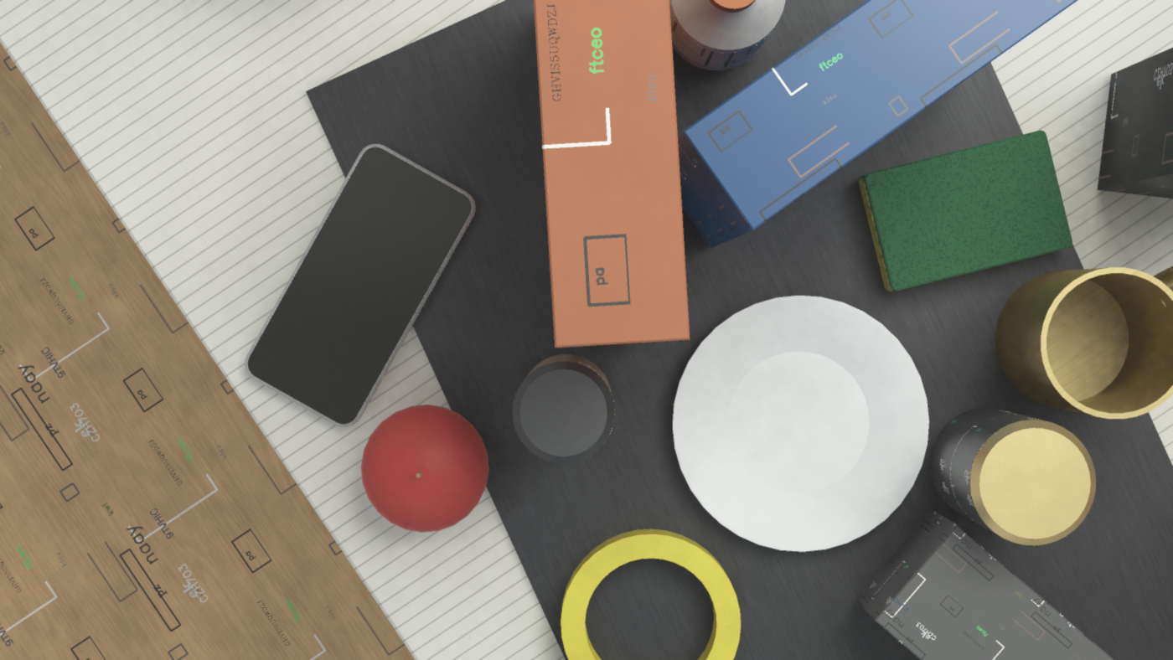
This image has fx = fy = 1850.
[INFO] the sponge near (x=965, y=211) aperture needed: 7 cm.
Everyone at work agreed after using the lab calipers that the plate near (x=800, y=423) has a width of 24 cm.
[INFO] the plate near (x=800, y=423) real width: 24 cm.
